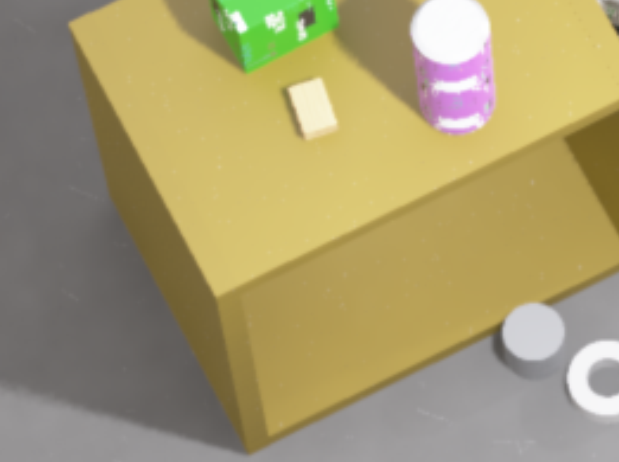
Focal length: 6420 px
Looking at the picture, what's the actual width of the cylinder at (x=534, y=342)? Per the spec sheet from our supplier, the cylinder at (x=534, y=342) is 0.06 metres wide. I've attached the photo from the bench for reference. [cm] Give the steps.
Physical size = 6.0 cm (as stated)
There's nothing to calculate: the width is 6.0 cm.
